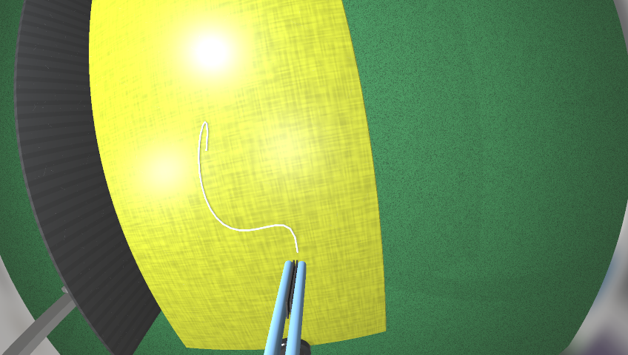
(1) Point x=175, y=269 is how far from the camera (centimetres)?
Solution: 43.7
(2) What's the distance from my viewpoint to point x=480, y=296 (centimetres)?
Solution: 132
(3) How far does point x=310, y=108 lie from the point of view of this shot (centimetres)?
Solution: 37.8
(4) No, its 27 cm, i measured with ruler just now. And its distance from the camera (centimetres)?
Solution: 27
